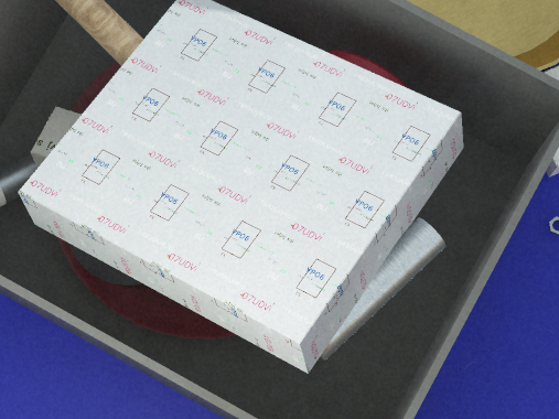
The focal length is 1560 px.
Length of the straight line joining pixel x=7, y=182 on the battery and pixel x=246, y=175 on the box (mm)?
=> Around 264 millimeters, point to point.
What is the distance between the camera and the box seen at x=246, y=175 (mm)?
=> 1023 millimeters from the camera.
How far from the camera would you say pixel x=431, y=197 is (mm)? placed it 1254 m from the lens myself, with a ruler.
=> 1254 m can't be right. It looks like about 1254 millimeters.
